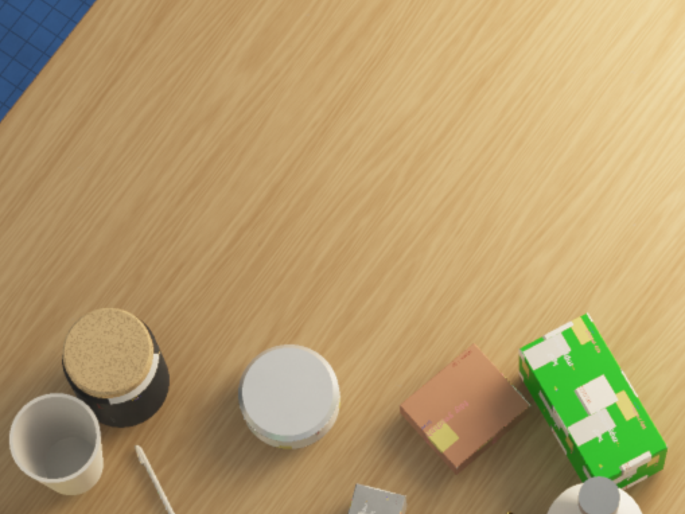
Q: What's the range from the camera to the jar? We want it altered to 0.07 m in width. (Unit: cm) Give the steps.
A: Physical span: about 7.9 cm
Edge pixels: (73, 388), (158, 346)
Span in pixels = sqrt((158 - 73)^2 + (388 - 346)^2) = 95 px
Focal length: about 2730 px
Distance from the camera = focal length * physical span / span in pixels = 2730 * 7.9 / 95 = 227.0 cm
